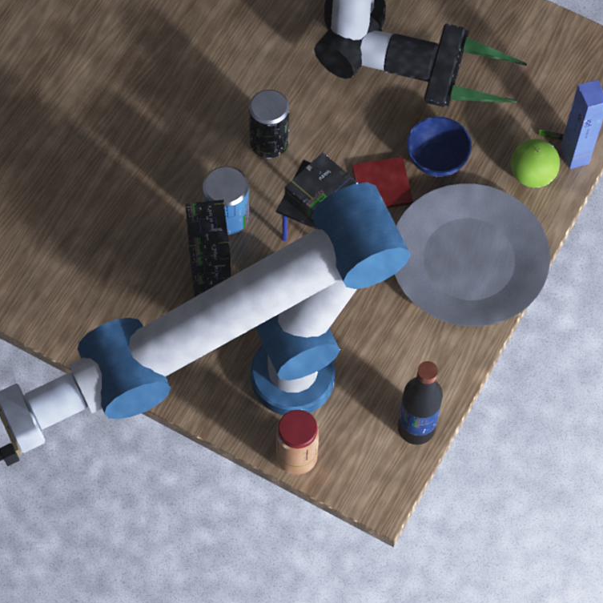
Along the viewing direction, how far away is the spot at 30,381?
Roughly 3.77 metres.

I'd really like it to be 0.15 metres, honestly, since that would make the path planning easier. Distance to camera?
Roughly 3.77 metres.

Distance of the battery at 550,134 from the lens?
Roughly 3.23 metres.

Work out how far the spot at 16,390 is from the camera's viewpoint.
Roughly 2.74 metres.

